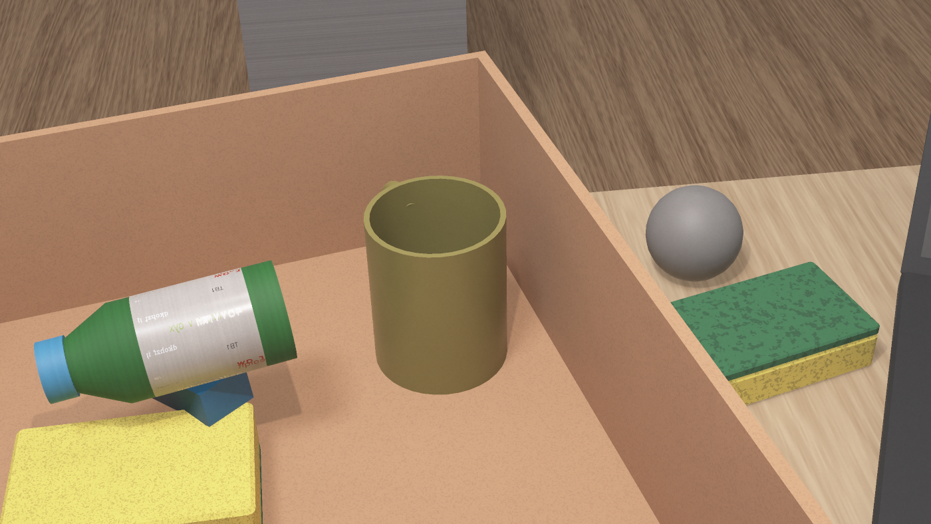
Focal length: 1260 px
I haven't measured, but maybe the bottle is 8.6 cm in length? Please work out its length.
~11.6 cm
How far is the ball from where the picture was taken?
~71.6 cm
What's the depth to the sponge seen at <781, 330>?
~67.1 cm
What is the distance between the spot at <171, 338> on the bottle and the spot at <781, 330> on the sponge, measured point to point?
~31.6 cm
